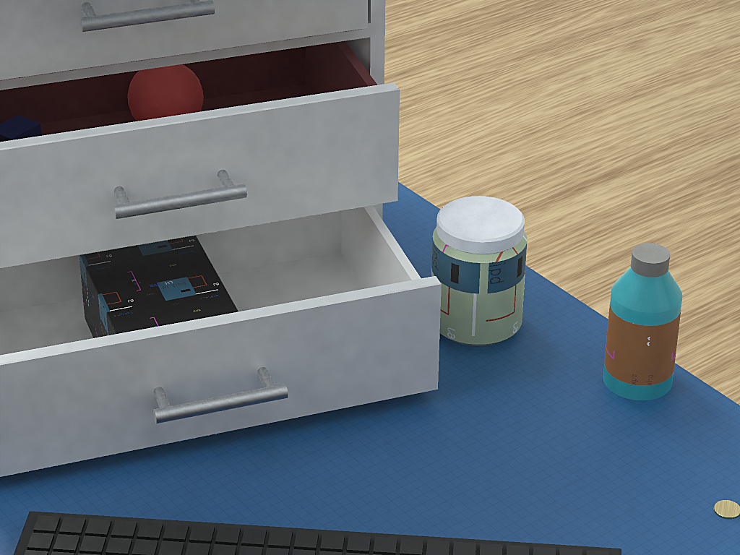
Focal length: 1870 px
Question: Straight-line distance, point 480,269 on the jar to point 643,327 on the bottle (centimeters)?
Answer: 14

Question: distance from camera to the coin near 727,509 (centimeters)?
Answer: 140

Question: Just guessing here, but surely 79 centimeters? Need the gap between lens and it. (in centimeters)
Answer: 140

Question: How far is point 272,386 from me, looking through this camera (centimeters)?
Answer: 141

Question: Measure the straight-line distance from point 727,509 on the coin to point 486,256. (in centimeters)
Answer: 29

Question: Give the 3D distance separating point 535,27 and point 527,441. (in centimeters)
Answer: 269

